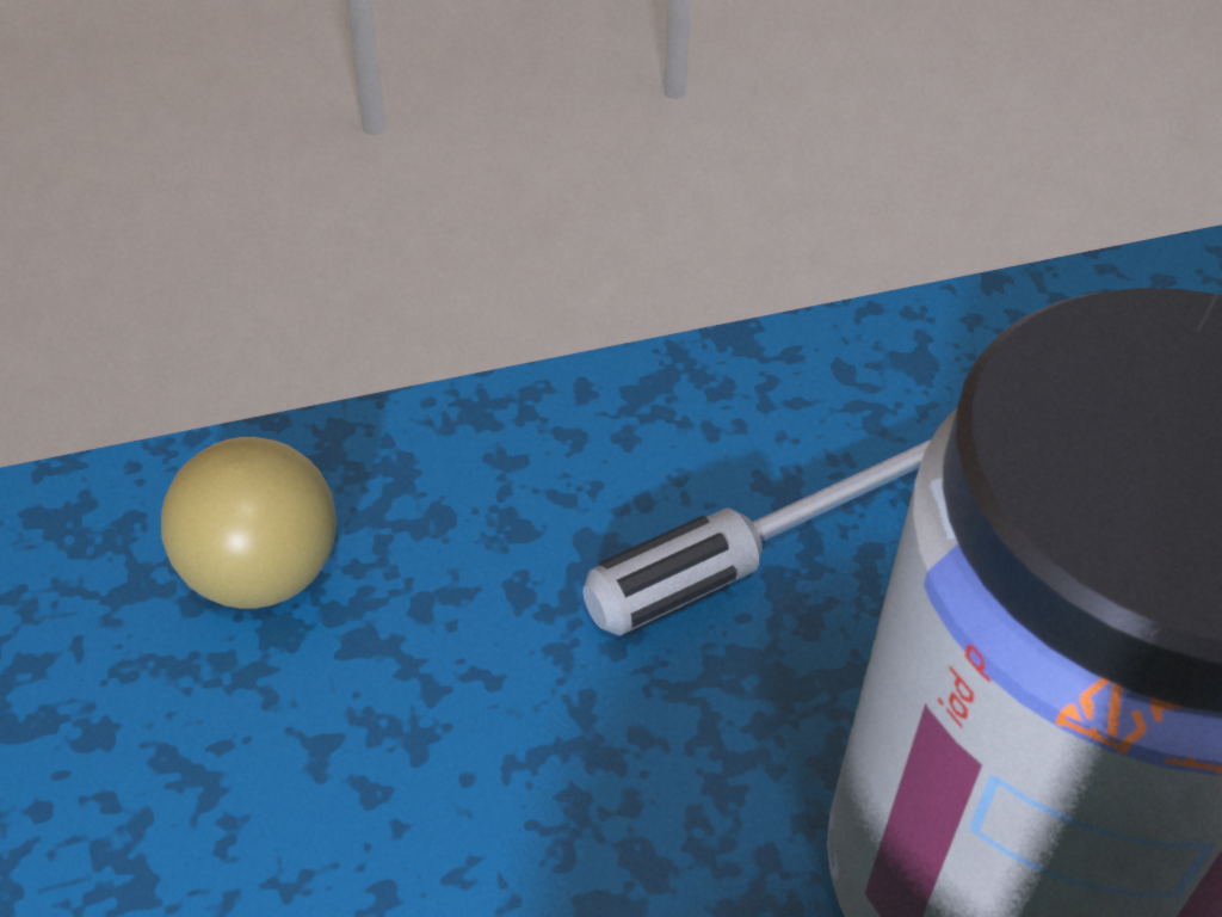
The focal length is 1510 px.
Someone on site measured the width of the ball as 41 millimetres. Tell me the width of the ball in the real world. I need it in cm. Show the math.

Real size ~ 4.1 cm (your figure)
There's nothing to calculate: the width is 4.1 cm.
